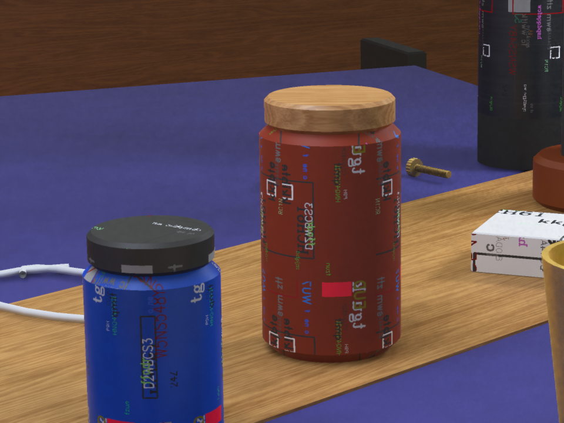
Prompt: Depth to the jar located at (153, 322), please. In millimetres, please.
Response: ~810 millimeters.

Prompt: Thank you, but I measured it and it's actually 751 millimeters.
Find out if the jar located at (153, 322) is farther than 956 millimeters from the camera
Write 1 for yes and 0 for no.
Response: 0

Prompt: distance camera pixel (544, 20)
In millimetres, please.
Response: ~1297 millimeters.

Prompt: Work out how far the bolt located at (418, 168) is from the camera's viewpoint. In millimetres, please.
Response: ~1306 millimeters.

